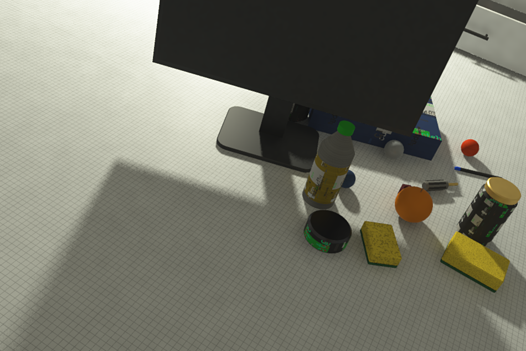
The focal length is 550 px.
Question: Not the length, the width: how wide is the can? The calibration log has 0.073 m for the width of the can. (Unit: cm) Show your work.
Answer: Real size ≈ 7.3 cm (given)
There's nothing to calculate: the width is 7.3 cm.
